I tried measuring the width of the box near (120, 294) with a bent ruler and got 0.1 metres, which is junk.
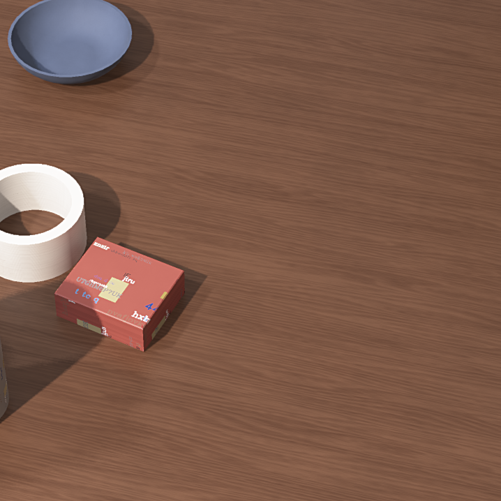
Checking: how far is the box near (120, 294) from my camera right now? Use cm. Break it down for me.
Physical size ≈ 9.0 cm
Edges: (70, 272), (170, 313)
Size in the image = √((170 − 70)² + (313 − 272)²) = 108 px
Focal length ≈ 1730 px
Distance = focal length × physical size ÷ size in the image = 1730 × 9.0 ÷ 108 = 144.2 cm
